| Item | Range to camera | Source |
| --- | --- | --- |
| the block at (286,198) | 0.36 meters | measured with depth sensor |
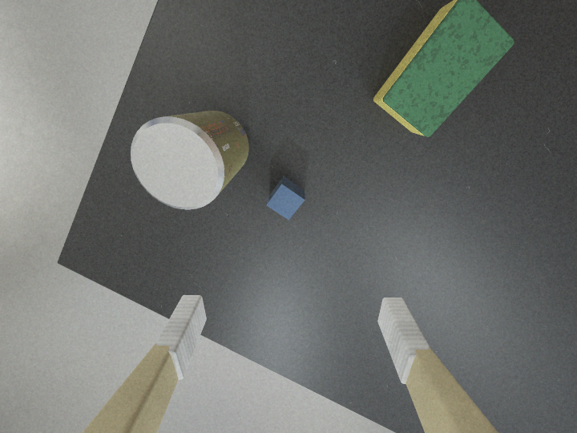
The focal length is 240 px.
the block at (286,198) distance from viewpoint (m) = 0.36
